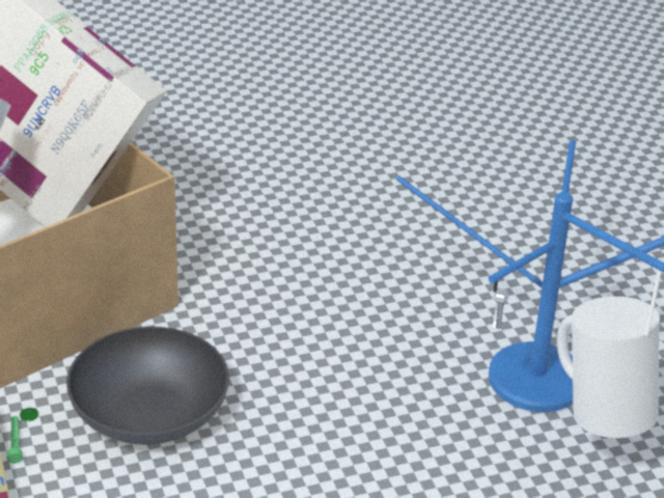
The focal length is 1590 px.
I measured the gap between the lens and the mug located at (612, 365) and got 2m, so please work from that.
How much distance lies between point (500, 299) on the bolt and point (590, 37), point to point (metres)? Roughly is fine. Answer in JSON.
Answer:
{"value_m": 1.2}
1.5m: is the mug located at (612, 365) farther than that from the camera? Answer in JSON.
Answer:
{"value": true}
